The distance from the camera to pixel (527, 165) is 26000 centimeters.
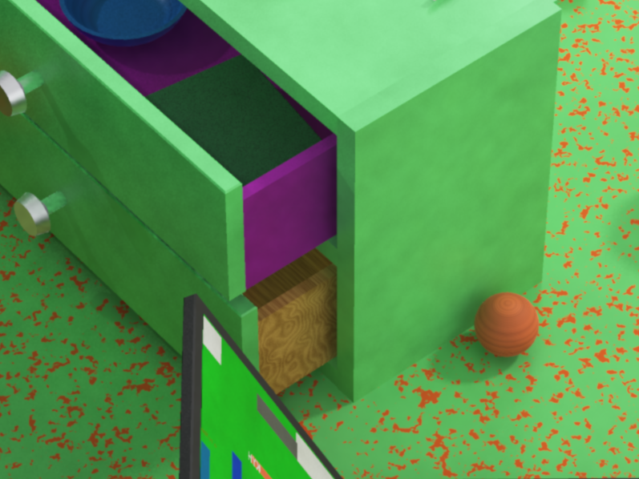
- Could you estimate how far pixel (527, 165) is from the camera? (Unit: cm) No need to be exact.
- That 26000 centimeters doesn't fit this picture. I'd estimate 187 centimeters.
